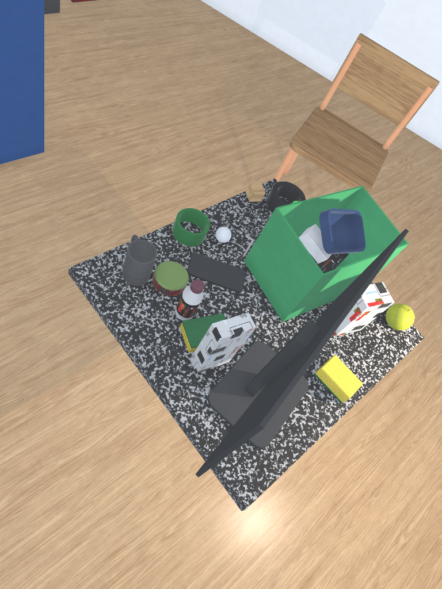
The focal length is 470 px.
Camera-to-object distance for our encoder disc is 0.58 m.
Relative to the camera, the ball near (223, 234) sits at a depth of 1.251 m.
